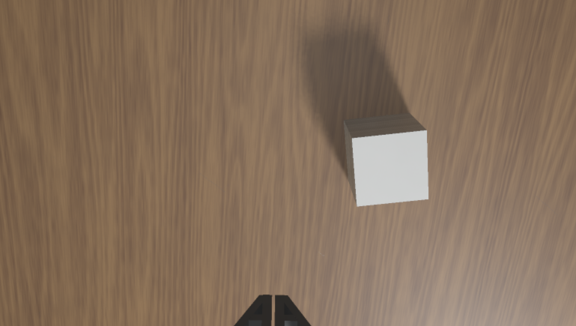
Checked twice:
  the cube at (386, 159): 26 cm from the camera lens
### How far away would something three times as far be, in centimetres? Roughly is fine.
78 cm

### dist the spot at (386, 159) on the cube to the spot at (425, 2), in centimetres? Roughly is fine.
8 cm

